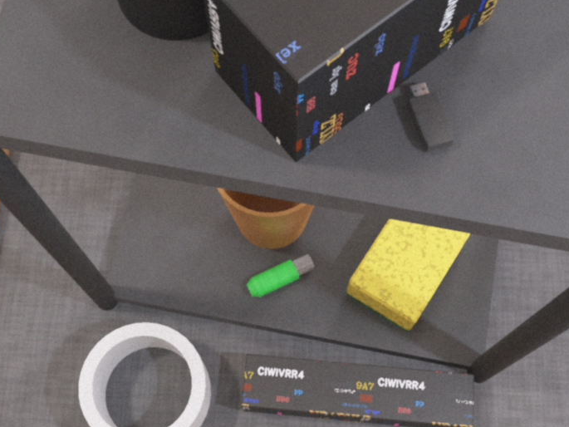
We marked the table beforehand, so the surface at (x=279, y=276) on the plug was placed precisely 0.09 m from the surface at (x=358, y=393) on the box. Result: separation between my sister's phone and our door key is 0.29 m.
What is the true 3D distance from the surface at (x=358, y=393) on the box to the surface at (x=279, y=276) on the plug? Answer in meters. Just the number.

0.09

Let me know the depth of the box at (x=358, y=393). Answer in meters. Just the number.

0.497

